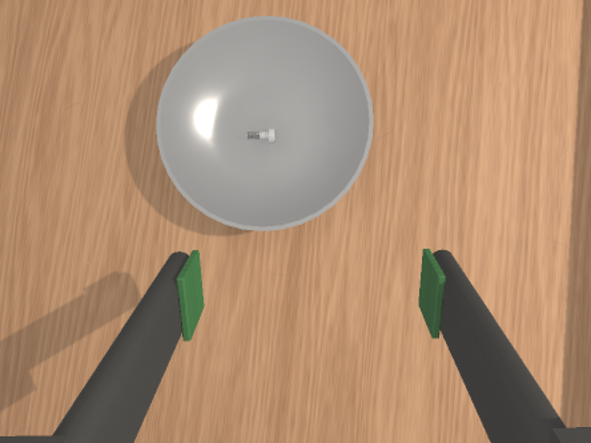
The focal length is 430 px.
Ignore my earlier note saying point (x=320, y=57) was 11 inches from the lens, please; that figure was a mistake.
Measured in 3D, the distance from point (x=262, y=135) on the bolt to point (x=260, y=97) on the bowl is 1.3 inches.
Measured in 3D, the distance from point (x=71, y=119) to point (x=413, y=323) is 12.5 inches.
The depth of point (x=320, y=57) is 12.4 inches.
